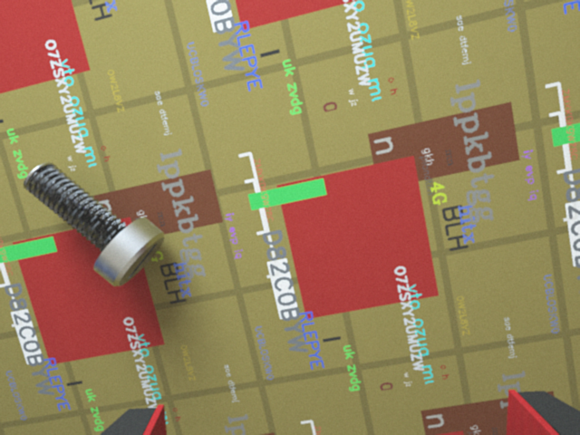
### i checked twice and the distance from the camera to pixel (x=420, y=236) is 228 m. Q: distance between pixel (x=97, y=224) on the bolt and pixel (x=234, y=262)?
76 millimetres

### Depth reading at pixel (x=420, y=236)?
That 228 m doesn't fit this picture. I'd estimate 228 millimetres.

